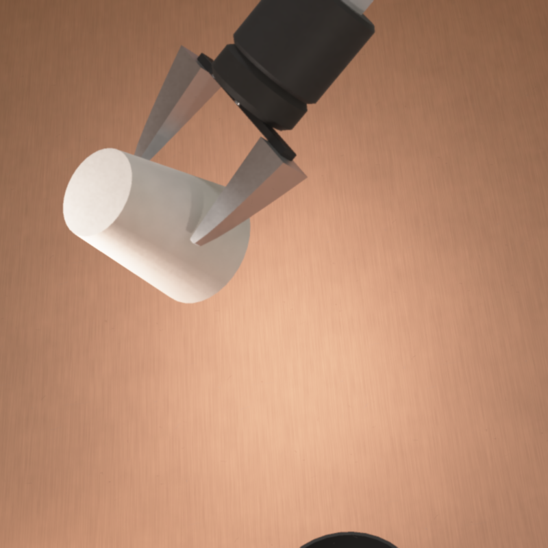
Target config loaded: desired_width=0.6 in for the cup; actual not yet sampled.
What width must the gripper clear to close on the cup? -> The width of the cup is 3 in.
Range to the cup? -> Along the camera's viewing axis, the cup is 37.9 in out.
